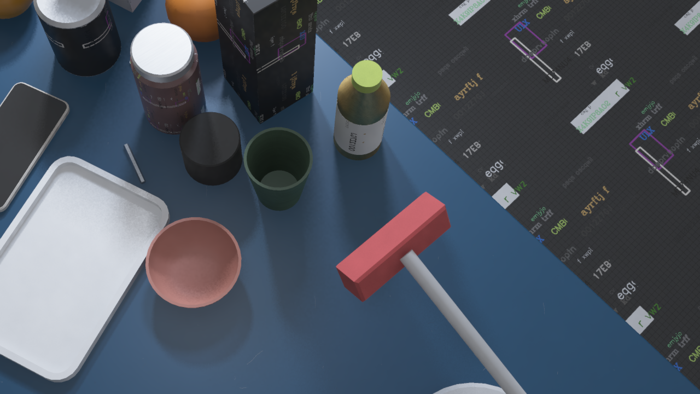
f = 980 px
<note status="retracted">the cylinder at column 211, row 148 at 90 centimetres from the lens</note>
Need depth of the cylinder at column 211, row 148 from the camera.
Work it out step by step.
True span ~ 6.2 cm
Endpoints: (181, 152), (240, 145)
Apparent span = sqrt((240 - 181)**2 + (152 - 145)**2) = 59 px
Depth = focal length * true span / apparent span = 980 * 6.2 / 59 = 103.0 cm
